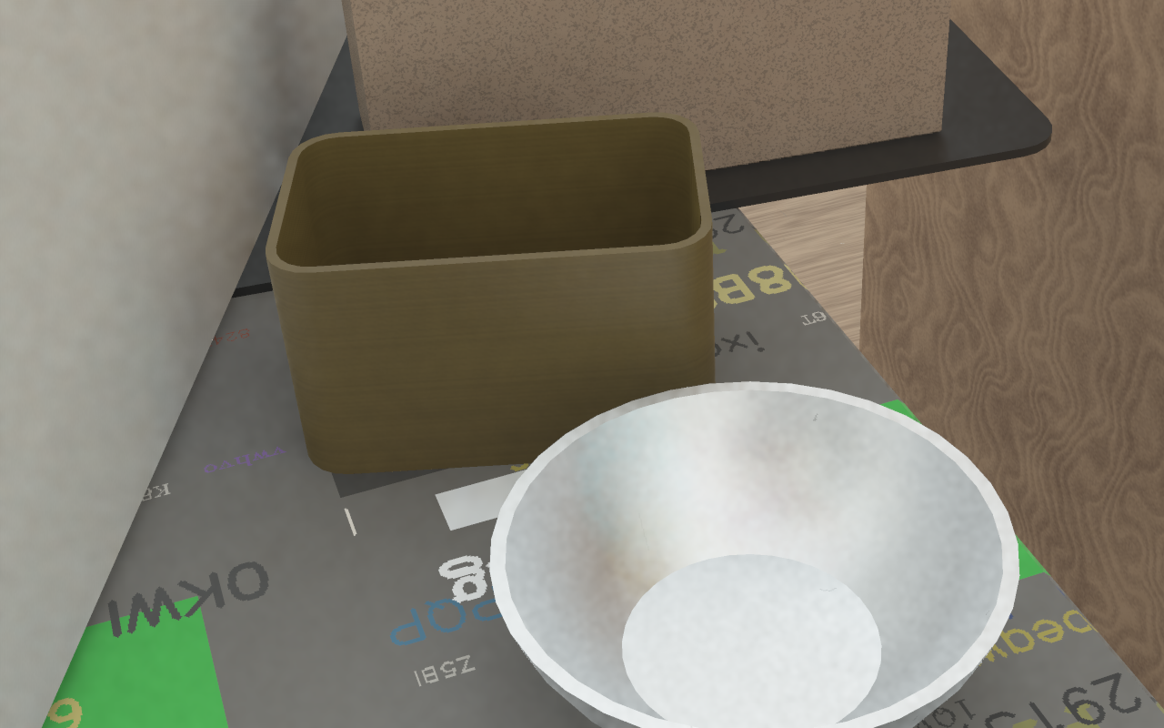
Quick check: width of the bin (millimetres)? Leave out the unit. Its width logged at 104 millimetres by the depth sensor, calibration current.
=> 104
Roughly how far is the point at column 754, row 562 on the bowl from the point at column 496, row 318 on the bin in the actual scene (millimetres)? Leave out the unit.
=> 83
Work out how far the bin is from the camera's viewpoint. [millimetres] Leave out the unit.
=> 392
